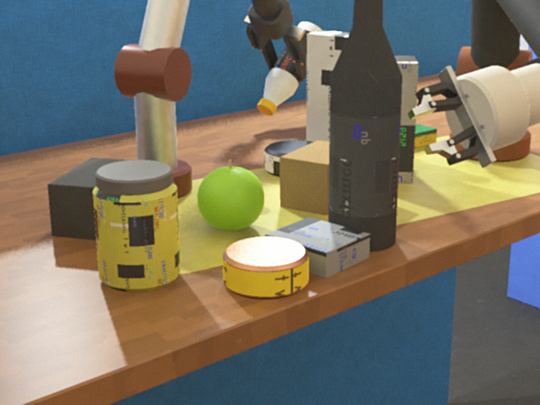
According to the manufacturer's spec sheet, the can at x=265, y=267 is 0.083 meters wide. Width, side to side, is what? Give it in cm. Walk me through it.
Physical size ≈ 8.3 cm (as stated)
So the width is 8.3 cm.
